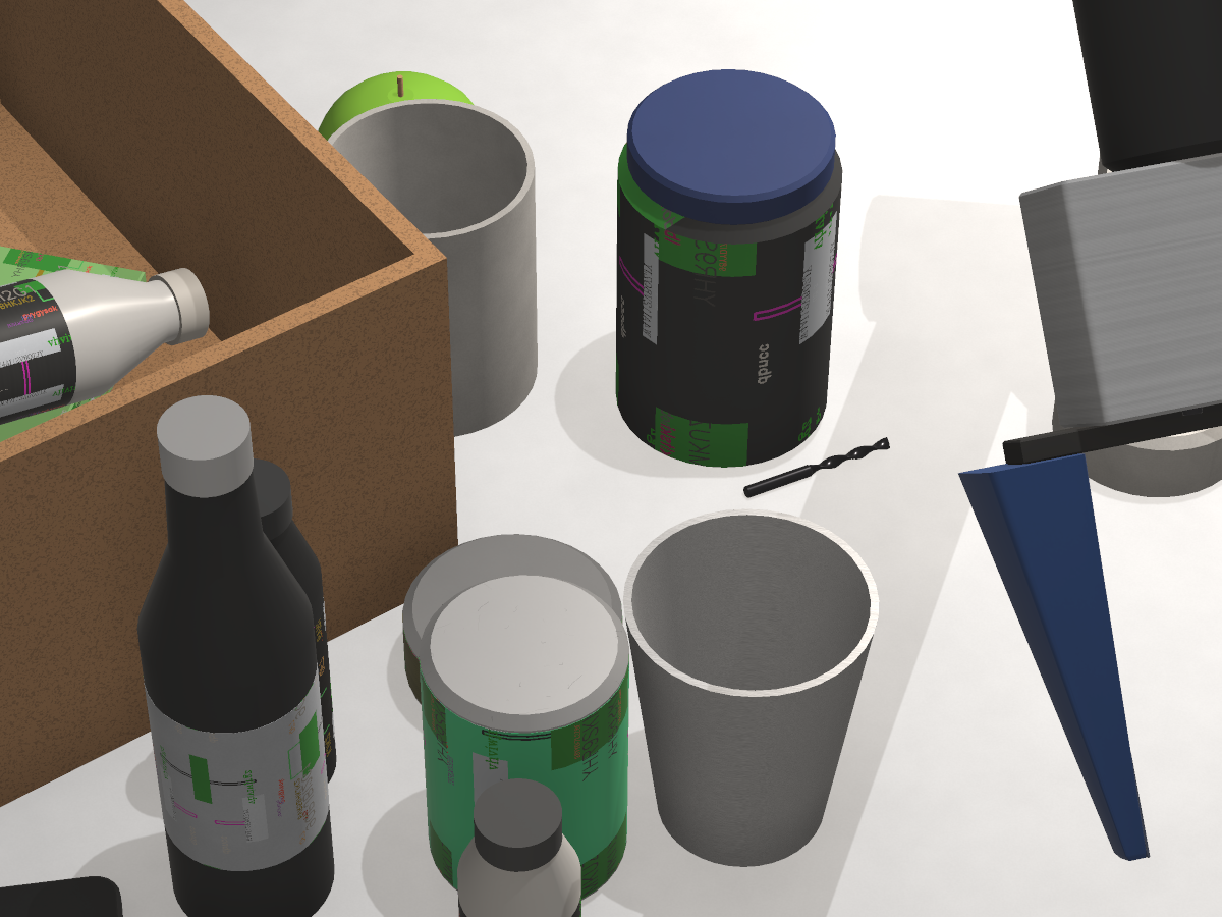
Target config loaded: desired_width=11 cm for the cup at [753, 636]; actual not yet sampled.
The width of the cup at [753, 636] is 8.3 cm.
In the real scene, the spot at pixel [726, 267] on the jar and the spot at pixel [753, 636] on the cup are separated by 15.1 cm, point to point.
